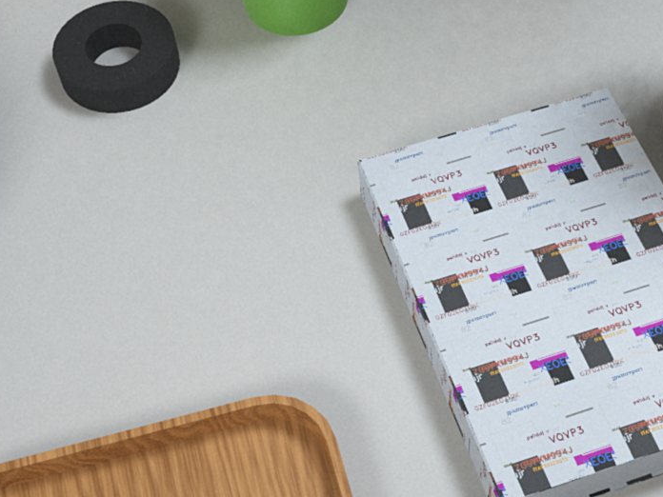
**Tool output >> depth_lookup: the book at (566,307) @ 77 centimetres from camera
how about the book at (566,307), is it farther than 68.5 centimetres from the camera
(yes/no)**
Yes

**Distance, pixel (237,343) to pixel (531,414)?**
It comes to 18.6 centimetres.

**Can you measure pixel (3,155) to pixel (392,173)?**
Straight line: 26.4 centimetres.

